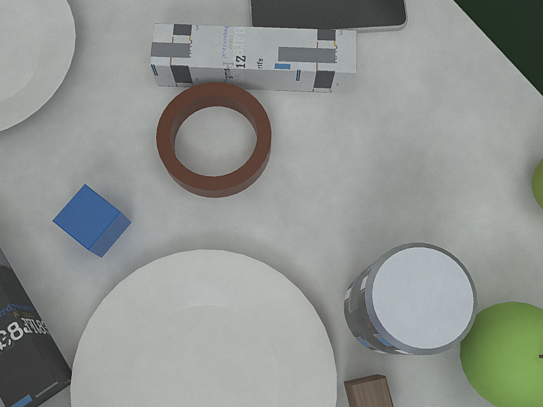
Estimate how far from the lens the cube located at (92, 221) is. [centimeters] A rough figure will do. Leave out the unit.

45

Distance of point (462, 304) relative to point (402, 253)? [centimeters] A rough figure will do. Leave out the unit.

5

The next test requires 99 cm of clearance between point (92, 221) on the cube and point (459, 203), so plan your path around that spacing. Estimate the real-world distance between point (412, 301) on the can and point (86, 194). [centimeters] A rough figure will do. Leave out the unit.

27

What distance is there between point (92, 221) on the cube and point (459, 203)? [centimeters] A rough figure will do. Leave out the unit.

32

